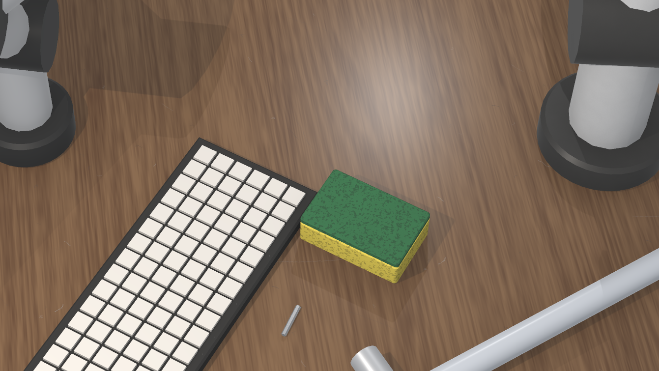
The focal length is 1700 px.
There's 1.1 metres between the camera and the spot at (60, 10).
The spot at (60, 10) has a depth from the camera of 1.1 metres.
